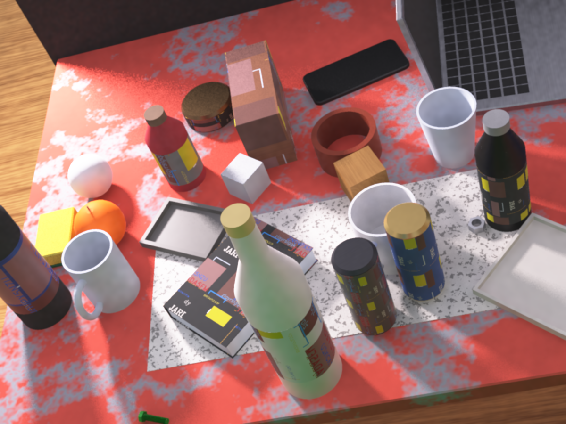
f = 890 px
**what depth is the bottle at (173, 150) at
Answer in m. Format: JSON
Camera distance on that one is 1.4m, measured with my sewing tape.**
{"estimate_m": 1.4}

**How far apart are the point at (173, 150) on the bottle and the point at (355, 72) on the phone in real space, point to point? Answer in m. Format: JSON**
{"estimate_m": 0.36}

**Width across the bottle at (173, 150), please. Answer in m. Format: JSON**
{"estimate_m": 0.07}

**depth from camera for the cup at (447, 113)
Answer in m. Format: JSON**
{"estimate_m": 1.35}

